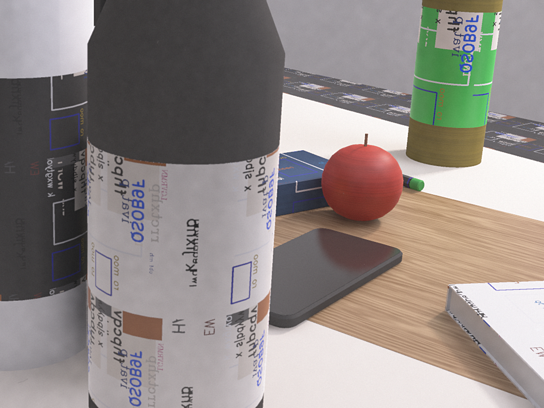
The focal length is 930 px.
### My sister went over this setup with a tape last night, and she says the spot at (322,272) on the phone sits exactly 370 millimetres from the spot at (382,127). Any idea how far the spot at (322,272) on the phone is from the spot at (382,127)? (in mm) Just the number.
370

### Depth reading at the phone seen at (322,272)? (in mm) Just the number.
483

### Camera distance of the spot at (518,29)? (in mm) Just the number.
3381

